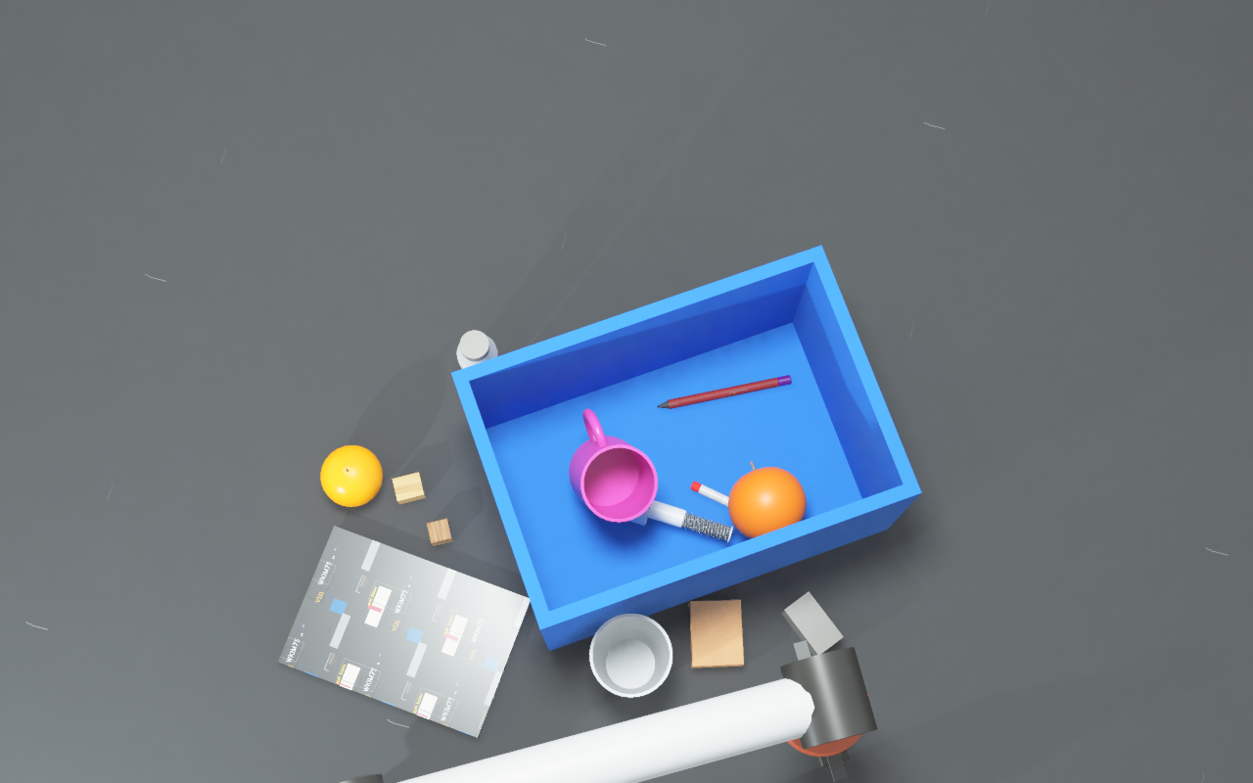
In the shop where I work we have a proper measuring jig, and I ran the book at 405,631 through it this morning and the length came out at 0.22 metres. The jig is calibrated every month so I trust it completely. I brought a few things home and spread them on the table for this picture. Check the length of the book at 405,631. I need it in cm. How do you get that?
Physical size = 22.0 cm (given)
Answer: 22.0 cm
